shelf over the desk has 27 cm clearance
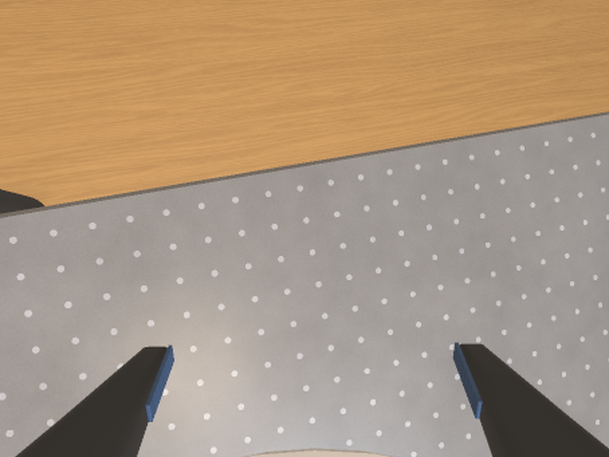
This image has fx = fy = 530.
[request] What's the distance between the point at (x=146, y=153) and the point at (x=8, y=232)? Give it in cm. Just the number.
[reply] 71.6
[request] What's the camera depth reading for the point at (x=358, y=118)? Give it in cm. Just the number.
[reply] 101.9
